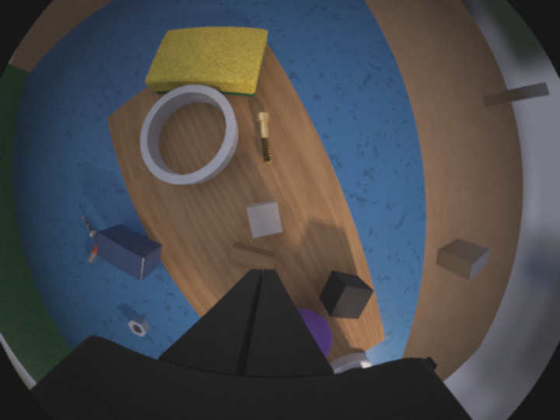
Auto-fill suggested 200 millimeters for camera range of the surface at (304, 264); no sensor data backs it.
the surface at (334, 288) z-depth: 180 millimeters
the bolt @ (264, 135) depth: 163 millimeters
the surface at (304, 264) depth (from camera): 195 millimeters
